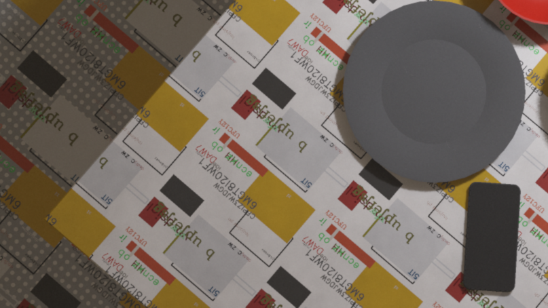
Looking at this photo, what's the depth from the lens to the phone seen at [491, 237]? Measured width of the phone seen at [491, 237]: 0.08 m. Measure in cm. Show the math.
True size ≈ 8.0 cm (your figure)
Opposite edges: (465, 235), (518, 238)
Apparent size = √((518 - 465)² + (238 - 235)²) = 53 px
Focal length ≈ 1500 px
Distance from the camera = focal length · true size / apparent size = 1500 · 8.0 / 53 = 226.4 cm
